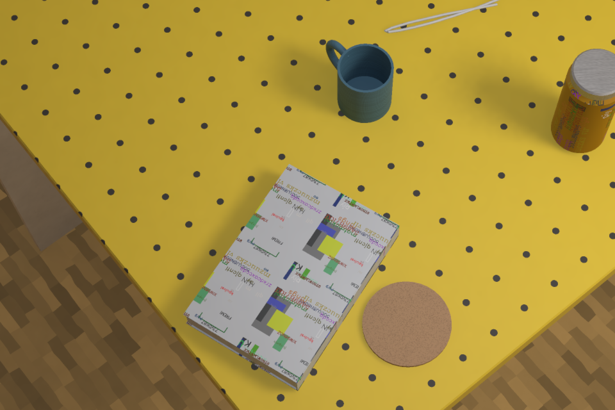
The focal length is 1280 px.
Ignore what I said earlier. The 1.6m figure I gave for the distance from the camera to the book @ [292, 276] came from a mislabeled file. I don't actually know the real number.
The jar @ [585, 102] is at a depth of 1.4m.
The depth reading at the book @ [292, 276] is 1.5m.
